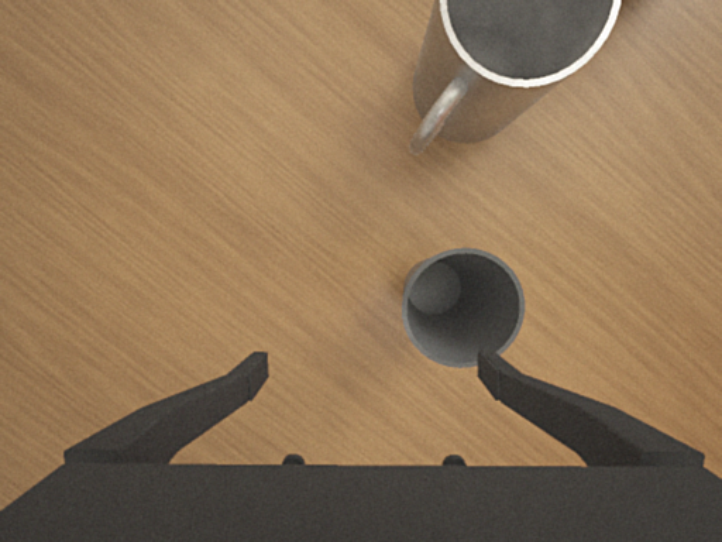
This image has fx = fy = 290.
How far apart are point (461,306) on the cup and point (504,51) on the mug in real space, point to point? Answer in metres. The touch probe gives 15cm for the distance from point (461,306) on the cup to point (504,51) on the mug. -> 0.15 m
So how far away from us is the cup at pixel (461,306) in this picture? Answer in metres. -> 0.178 m.
